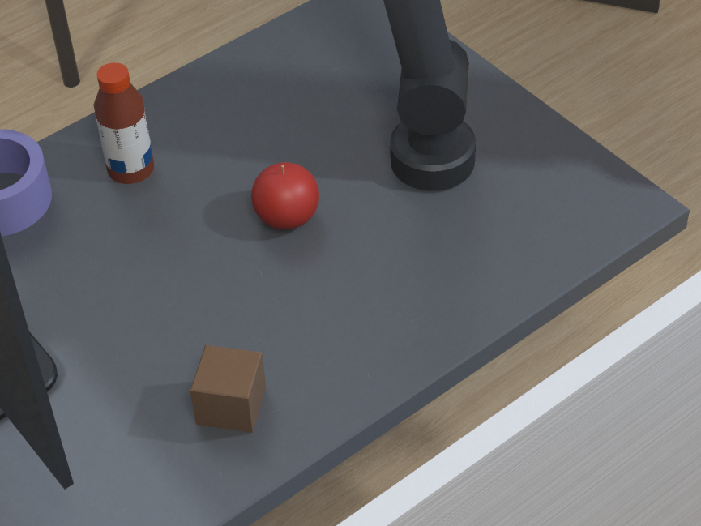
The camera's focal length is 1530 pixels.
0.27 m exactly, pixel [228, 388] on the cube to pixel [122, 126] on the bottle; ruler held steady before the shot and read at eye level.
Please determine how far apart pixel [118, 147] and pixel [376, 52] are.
Approx. 0.27 m
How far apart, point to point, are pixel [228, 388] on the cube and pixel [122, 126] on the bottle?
0.27 m
